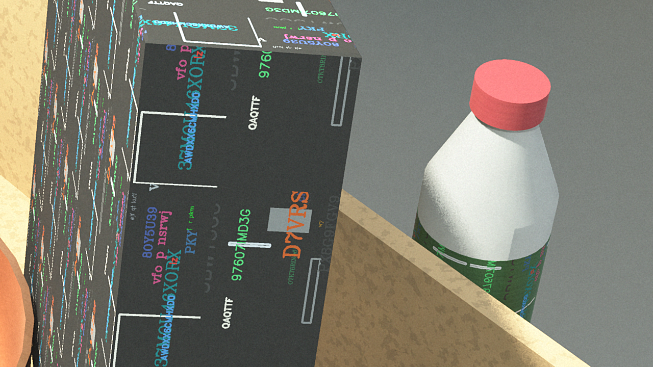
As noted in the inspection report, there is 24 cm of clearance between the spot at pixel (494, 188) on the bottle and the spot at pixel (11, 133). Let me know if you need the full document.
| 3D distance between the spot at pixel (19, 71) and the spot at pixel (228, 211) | 40 cm |
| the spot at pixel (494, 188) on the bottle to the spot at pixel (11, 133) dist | 24 cm |
